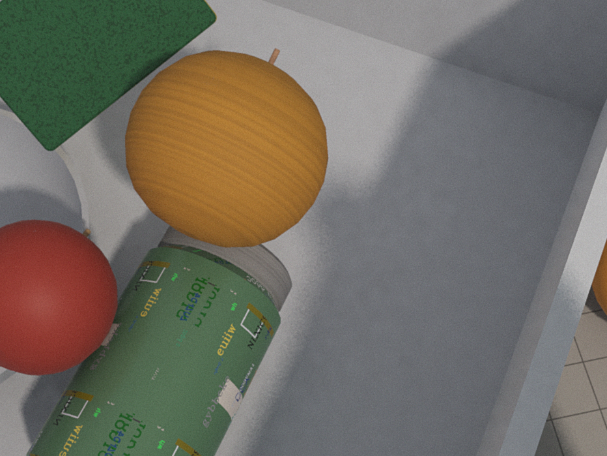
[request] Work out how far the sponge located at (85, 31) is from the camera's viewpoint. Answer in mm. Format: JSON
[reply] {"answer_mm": 419}
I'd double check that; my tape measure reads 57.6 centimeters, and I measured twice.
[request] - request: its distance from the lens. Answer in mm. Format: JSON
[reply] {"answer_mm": 576}
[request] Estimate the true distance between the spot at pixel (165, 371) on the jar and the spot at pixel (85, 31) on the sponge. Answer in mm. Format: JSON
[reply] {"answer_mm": 214}
